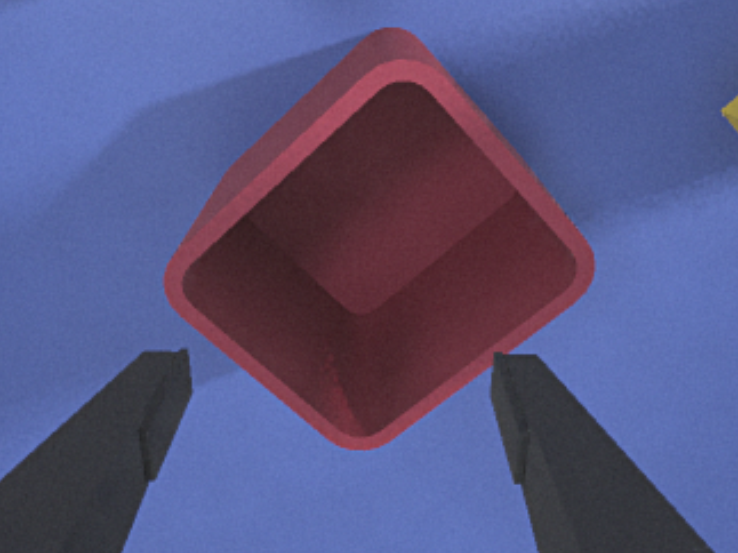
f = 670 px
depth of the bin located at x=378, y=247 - 0.26 metres.
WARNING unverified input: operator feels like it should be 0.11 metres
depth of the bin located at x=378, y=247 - 0.26 metres.
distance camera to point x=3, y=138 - 0.24 metres.
